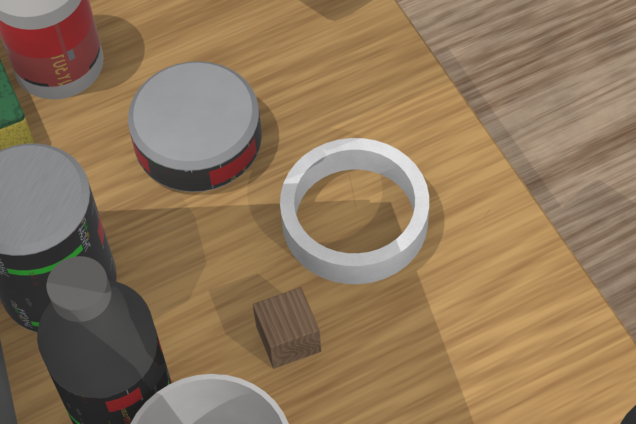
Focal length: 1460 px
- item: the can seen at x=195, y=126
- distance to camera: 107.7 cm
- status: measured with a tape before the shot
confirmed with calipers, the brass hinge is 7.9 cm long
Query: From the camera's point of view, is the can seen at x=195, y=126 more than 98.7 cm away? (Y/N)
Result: Y
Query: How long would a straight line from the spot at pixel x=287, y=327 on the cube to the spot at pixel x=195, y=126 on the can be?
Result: Straight line: 17.7 cm.
